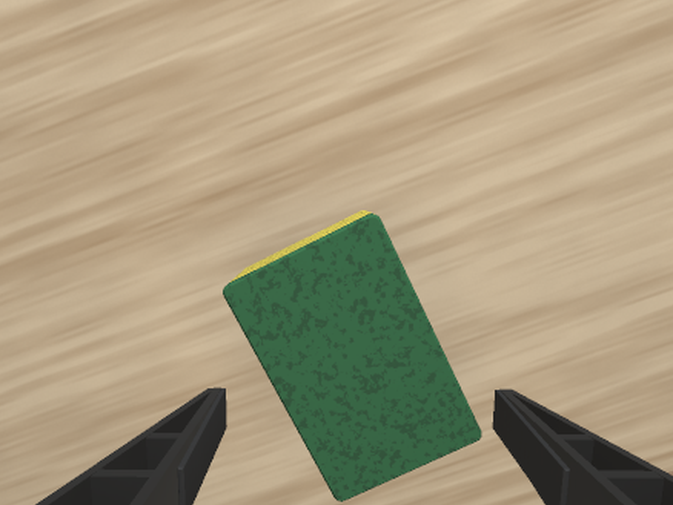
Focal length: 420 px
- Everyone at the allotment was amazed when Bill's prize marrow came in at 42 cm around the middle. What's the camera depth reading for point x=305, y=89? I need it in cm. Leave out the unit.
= 17.6
